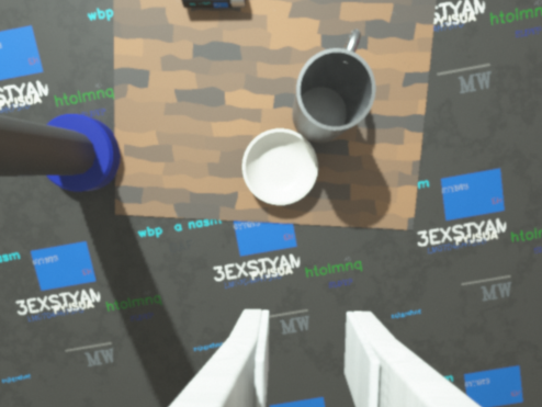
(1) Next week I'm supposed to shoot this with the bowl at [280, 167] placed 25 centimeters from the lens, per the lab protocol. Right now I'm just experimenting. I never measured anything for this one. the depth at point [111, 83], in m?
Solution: Estimated at 0.385 meters.
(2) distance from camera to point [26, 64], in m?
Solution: 0.387 meters from the camera.
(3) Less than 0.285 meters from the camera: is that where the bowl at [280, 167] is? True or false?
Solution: False.
